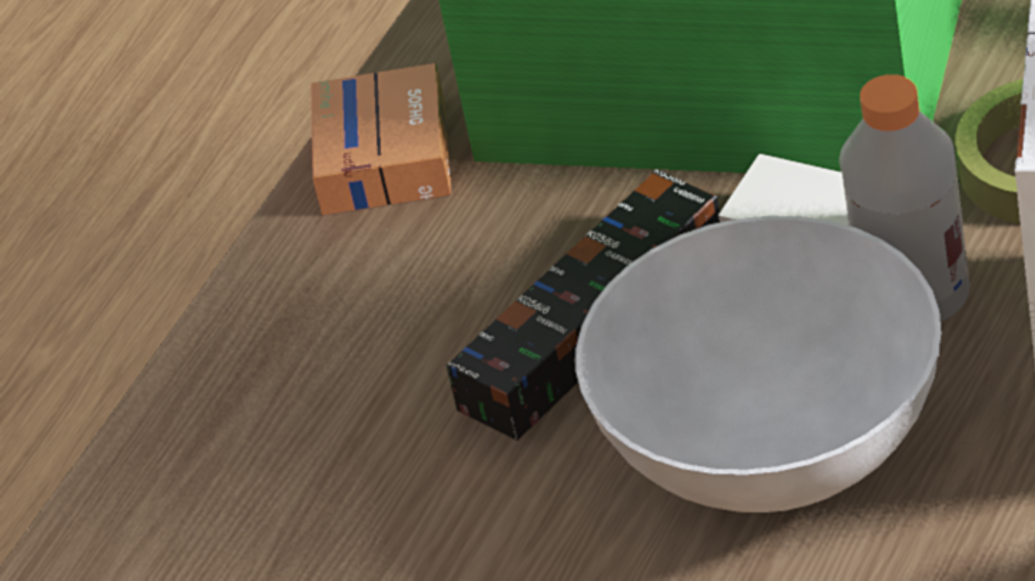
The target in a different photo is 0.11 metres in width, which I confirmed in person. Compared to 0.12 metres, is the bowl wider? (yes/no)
Yes.

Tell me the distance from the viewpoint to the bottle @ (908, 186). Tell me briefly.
The depth of the bottle @ (908, 186) is 2.11 metres.

